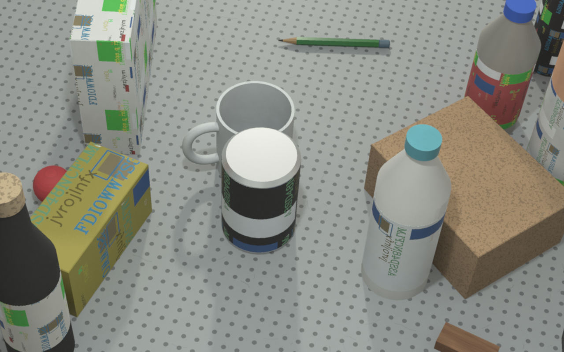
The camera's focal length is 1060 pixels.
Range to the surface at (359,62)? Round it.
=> 122 cm
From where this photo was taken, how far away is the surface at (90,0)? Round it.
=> 103 cm
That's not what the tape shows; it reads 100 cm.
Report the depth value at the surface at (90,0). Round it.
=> 100 cm
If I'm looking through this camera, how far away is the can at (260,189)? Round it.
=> 94 cm
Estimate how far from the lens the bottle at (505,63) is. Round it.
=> 104 cm
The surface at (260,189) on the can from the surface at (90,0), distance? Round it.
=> 25 cm
